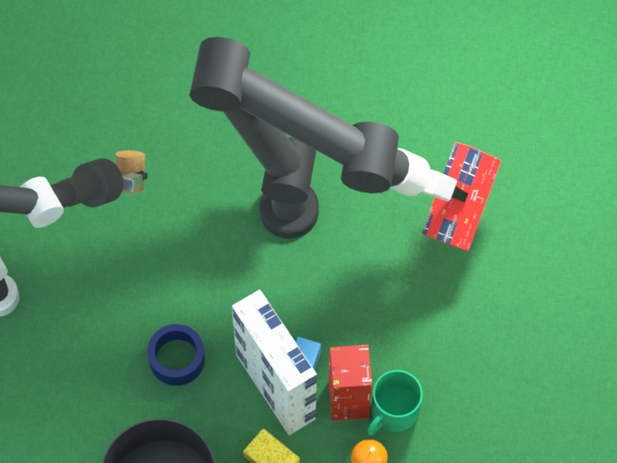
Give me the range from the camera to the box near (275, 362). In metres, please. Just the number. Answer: 3.13
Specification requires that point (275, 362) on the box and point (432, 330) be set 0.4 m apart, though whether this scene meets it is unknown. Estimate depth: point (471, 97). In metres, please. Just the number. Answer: 3.61
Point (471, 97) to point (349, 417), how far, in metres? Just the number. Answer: 0.7
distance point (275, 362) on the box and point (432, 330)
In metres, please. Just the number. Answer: 0.41
